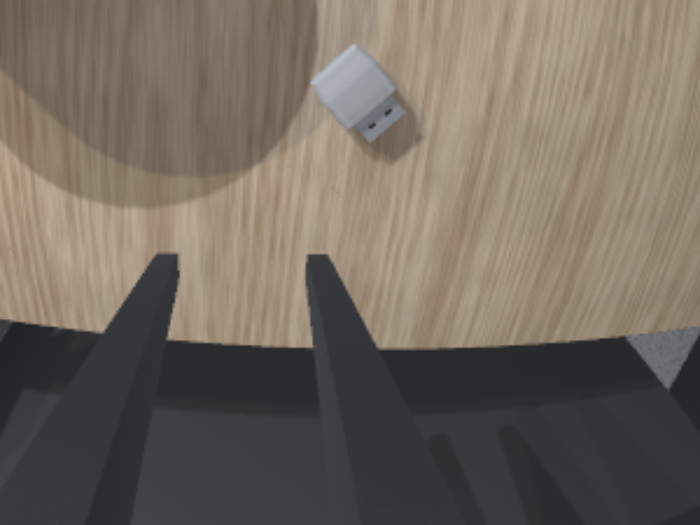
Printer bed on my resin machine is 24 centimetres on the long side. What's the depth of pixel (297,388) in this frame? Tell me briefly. Somewhere near 35.9 centimetres.
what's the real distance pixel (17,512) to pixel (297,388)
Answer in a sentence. It's about 31.3 centimetres.
